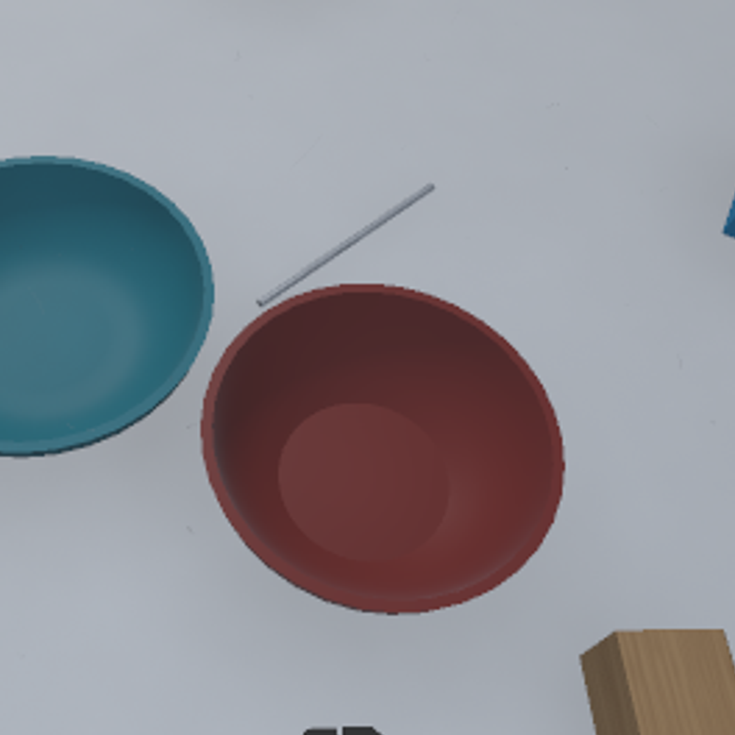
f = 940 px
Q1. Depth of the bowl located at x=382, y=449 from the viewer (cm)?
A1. 27.8 cm

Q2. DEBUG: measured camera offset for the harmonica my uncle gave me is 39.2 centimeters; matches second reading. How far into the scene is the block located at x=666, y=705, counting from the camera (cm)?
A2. 23.1 cm

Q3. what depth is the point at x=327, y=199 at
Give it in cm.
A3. 33 cm

